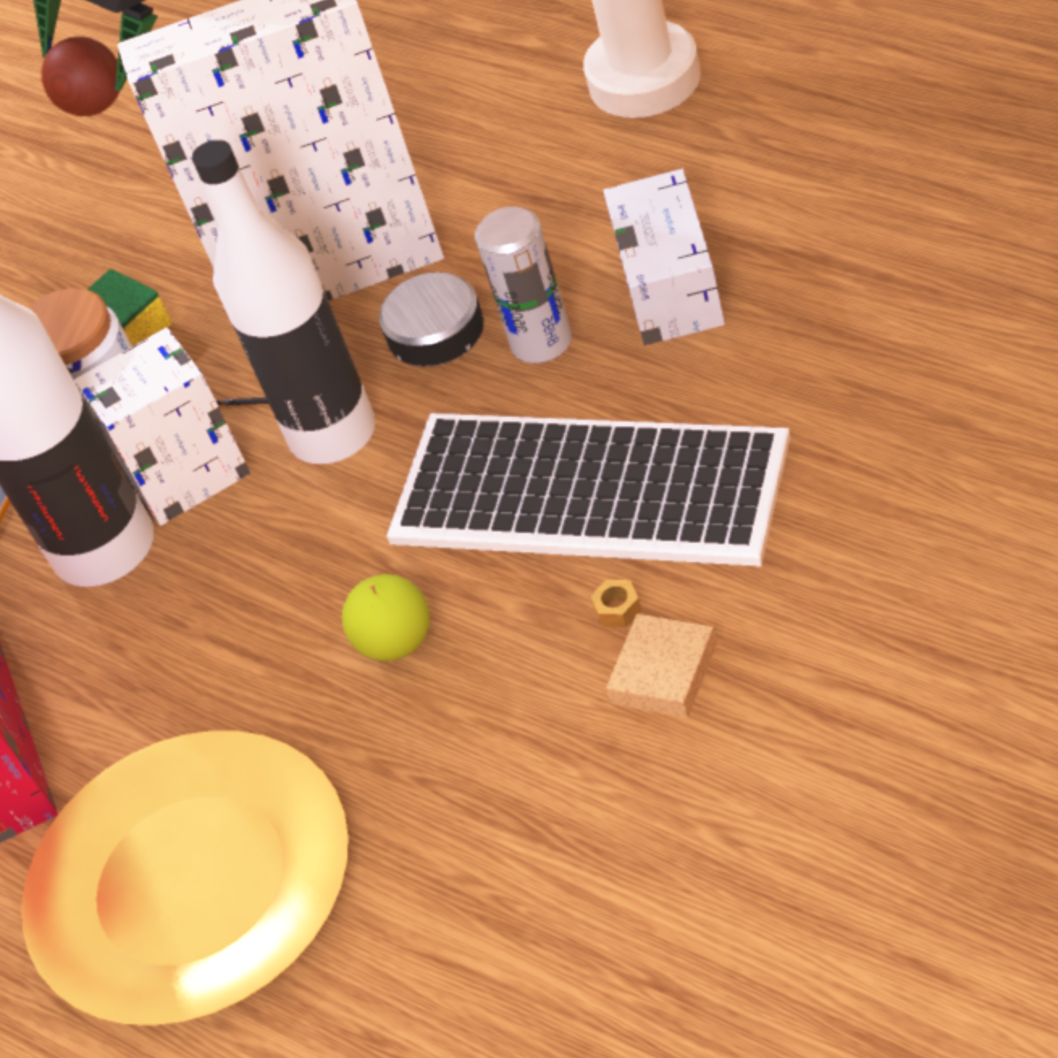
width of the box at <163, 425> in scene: 0.09m
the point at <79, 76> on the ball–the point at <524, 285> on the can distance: 0.42m
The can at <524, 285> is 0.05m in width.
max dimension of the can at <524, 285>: 0.13m
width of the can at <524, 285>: 0.05m
